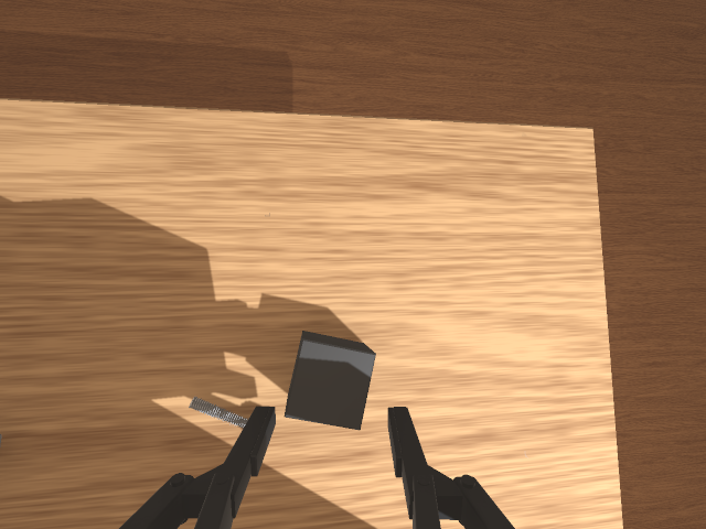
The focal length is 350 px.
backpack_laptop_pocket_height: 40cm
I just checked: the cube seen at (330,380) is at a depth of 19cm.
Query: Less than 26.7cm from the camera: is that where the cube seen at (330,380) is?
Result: Yes.
